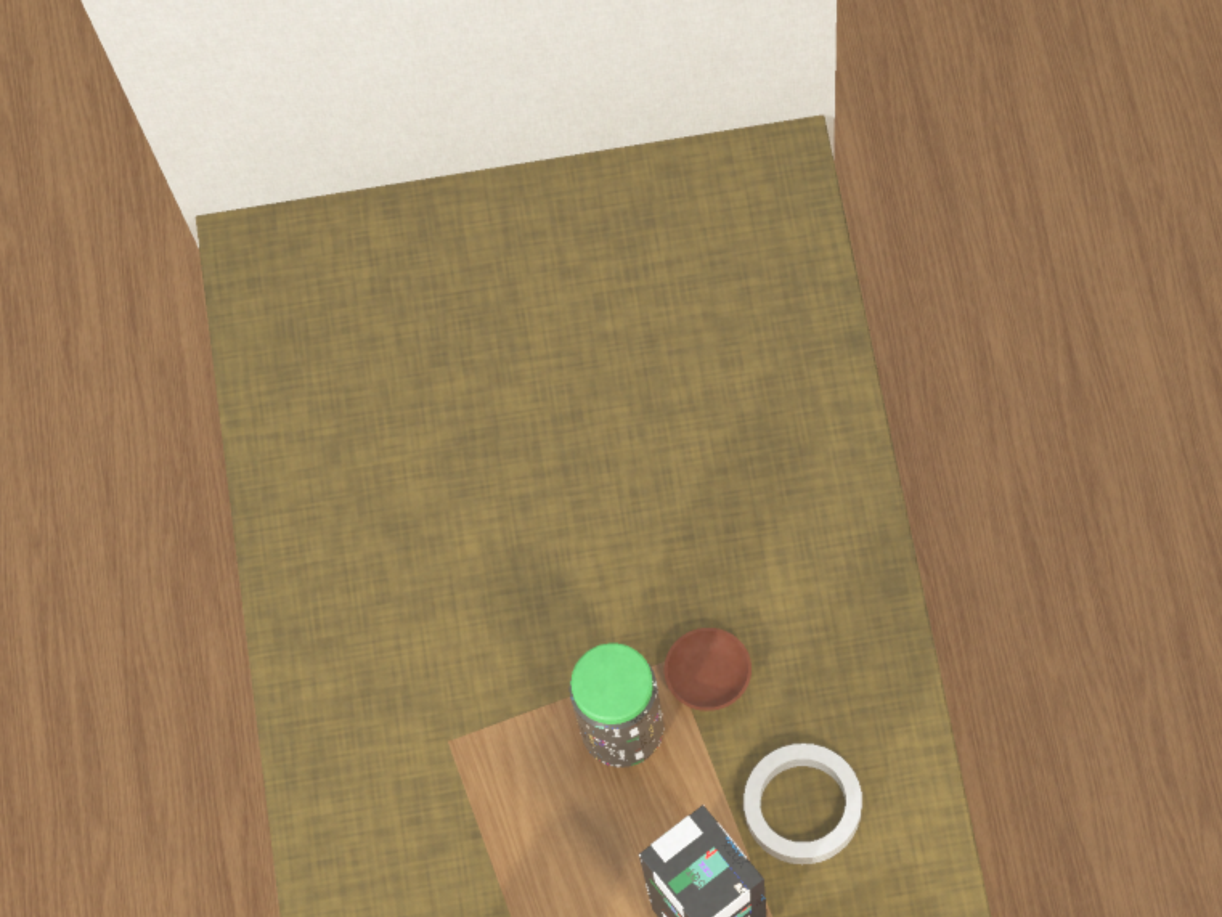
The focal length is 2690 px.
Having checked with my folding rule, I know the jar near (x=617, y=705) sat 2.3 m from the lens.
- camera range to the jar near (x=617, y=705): 2.3 m
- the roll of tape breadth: 0.1 m
